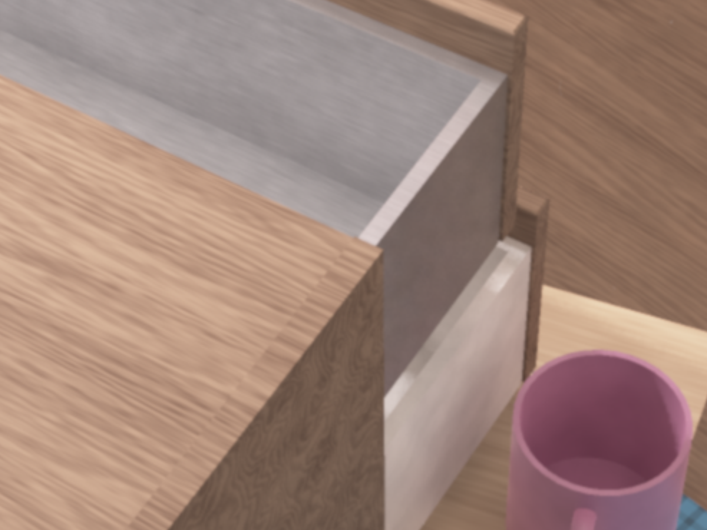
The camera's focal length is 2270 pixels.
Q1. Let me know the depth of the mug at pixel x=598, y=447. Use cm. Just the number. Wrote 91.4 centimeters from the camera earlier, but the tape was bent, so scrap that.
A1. 116.1

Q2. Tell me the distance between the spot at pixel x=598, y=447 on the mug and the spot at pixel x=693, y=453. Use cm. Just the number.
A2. 76.2

